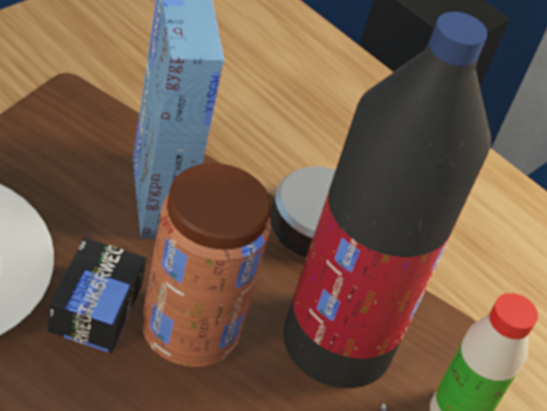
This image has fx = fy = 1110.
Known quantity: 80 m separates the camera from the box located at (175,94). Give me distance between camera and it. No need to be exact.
I think there's been a mix-up: it looks like 80cm, not 80 m.

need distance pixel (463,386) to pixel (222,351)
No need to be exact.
18cm

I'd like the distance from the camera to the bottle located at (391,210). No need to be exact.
71cm

